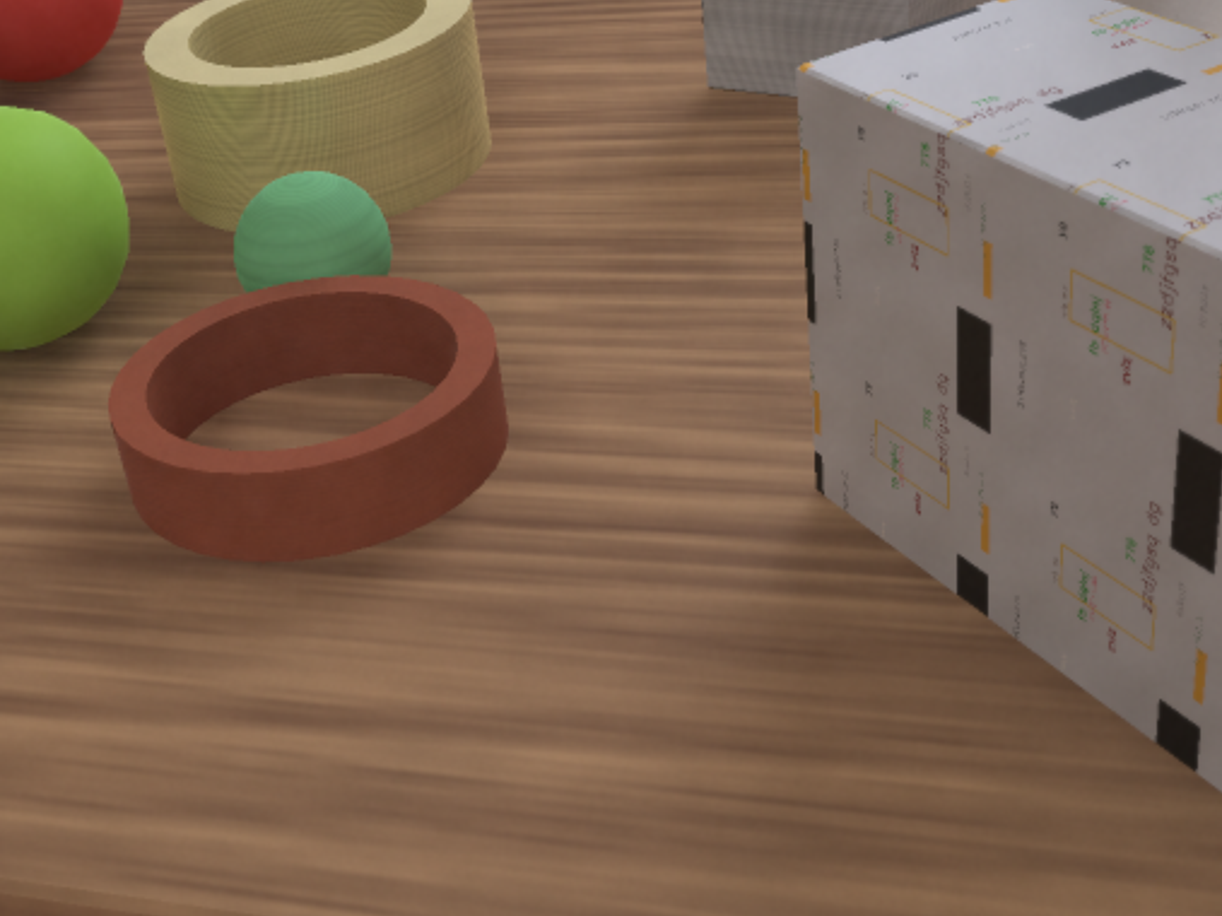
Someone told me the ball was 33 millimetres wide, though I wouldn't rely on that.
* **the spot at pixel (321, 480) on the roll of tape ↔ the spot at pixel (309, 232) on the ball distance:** 101 millimetres
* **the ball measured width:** 39 millimetres
